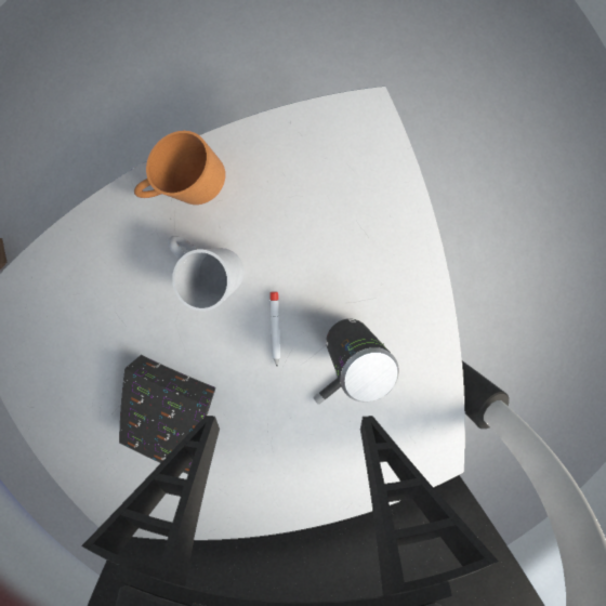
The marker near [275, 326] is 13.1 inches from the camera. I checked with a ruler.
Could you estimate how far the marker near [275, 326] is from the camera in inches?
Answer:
13.1
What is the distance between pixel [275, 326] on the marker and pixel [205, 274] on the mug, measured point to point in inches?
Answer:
4.2
